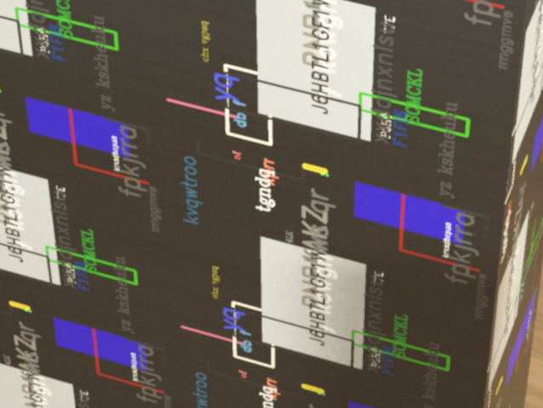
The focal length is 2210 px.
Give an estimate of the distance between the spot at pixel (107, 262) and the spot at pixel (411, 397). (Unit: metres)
0.076
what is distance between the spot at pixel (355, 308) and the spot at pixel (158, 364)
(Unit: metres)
0.063
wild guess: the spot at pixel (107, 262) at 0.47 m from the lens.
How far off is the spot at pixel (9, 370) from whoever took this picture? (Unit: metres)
0.552
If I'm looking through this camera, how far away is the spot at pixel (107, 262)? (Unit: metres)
0.505
